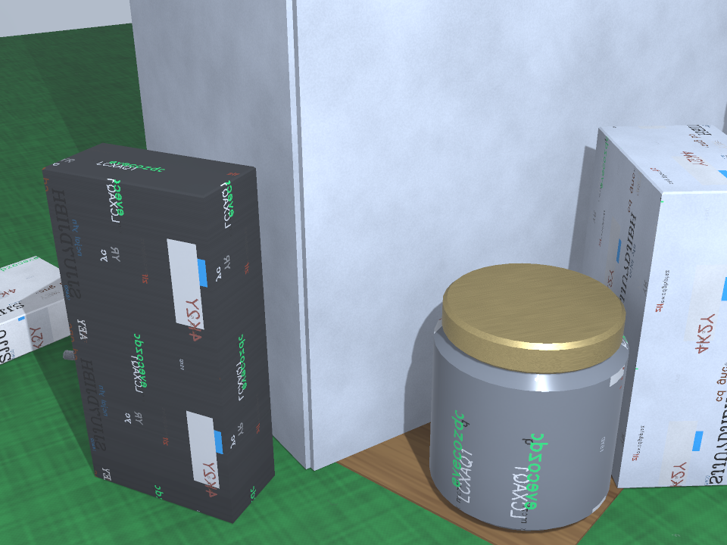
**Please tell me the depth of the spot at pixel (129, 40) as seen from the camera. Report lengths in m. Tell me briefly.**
Estimated at 1.447 m.

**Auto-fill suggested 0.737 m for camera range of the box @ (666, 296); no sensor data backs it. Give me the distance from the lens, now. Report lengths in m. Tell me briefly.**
Around 0.391 m.

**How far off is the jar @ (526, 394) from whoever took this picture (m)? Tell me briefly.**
Around 0.373 m.

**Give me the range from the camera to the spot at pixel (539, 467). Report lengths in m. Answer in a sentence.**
I'd say 0.388 m.

